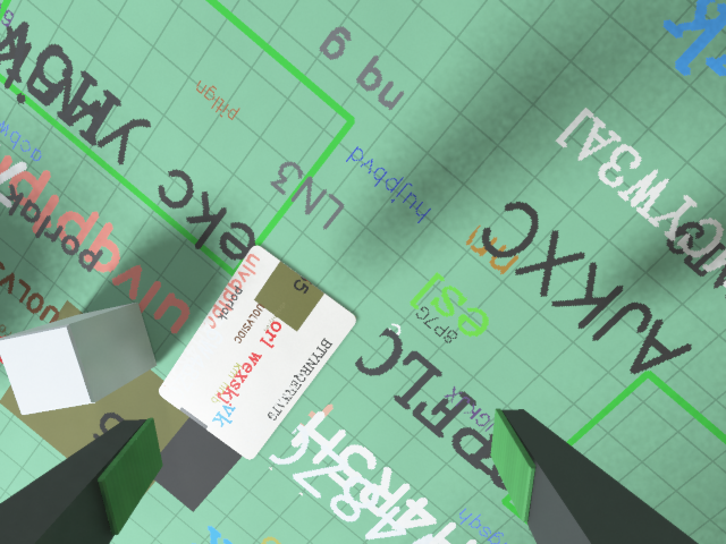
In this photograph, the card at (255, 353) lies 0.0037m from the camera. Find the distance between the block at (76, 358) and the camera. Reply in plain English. 0.13m or so.
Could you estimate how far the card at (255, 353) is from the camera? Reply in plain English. About 0.16m, going by the photo. Is 0.0037m a typo?
